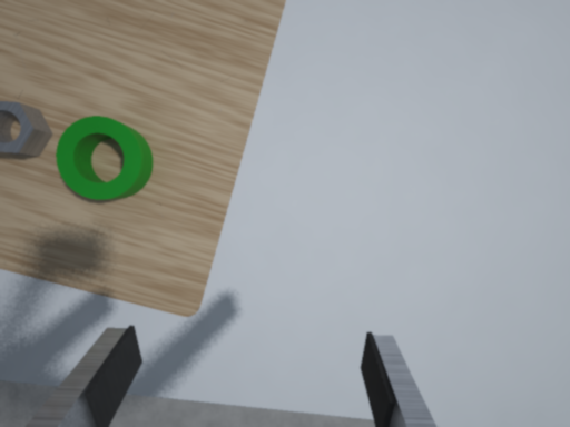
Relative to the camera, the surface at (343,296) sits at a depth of 222 millimetres.
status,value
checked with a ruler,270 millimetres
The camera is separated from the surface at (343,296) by 270 millimetres.
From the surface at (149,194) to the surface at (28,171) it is 103 millimetres.
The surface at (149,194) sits 255 millimetres from the camera.
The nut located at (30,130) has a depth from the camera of 227 millimetres.
